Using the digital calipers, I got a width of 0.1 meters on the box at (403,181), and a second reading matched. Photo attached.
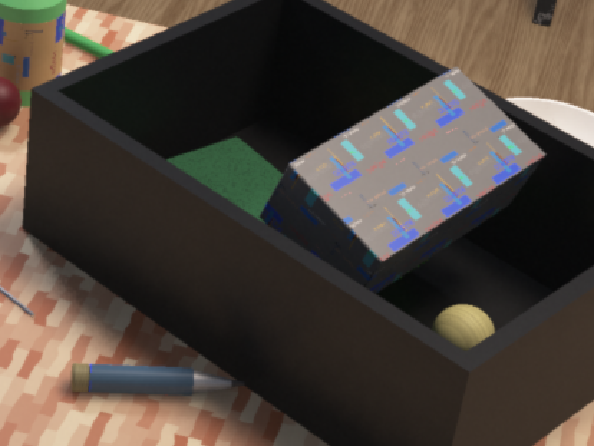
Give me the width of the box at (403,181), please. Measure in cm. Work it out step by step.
Real size ≈ 10.0 cm, as given
No estimate is needed, so the answer is 10.0 cm.
